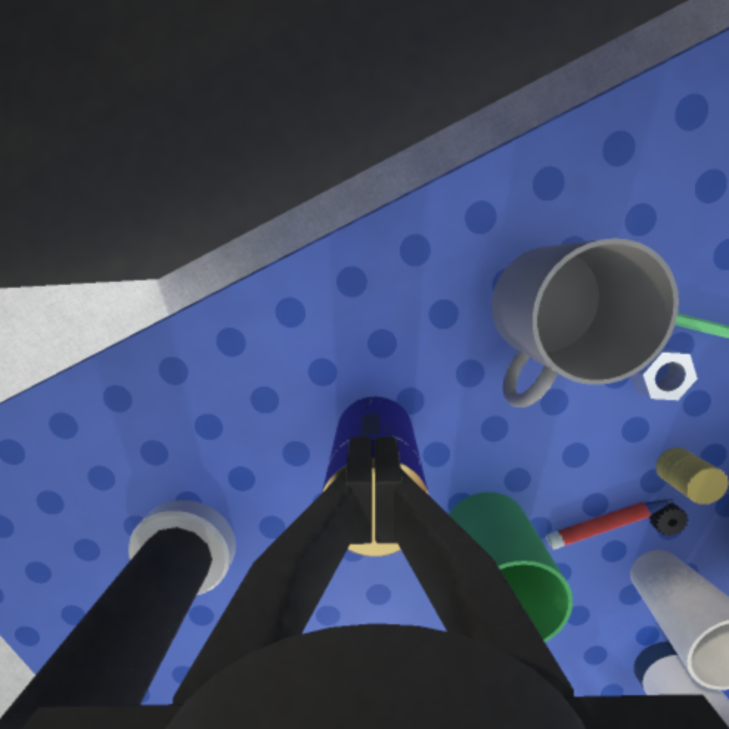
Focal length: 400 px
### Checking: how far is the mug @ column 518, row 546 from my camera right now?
11.5 in

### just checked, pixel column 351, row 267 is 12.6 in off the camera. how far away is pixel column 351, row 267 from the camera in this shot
12.6 in

